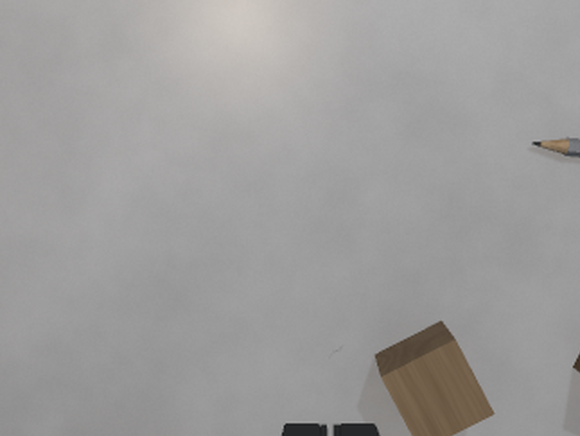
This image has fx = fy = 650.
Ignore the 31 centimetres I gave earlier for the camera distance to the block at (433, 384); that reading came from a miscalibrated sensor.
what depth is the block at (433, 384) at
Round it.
Around 23 centimetres

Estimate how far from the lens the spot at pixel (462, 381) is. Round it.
Around 23 centimetres

